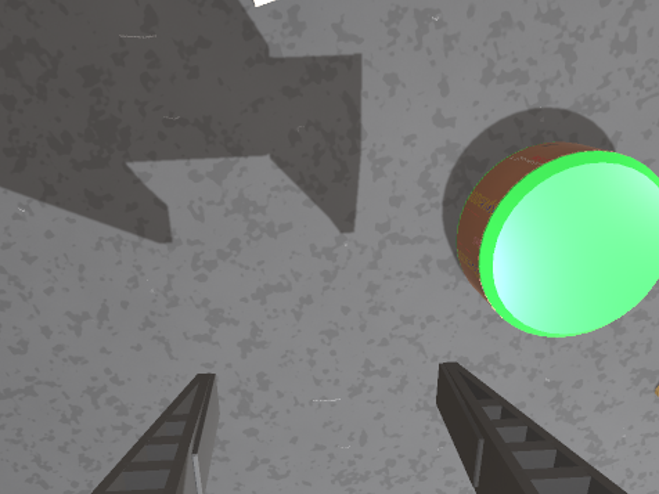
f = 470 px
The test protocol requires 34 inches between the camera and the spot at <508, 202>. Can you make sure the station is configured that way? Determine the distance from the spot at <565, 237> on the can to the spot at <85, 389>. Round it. roughly 9 inches
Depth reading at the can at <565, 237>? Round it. Roughly 8 inches.
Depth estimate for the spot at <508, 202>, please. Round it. I'd say 8 inches.
